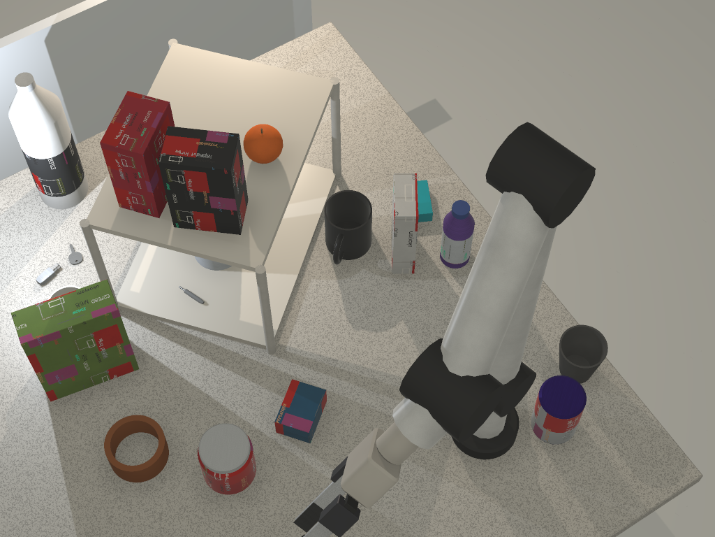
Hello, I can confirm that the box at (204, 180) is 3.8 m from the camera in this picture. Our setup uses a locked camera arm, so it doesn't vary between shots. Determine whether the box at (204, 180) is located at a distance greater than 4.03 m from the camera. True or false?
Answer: False.
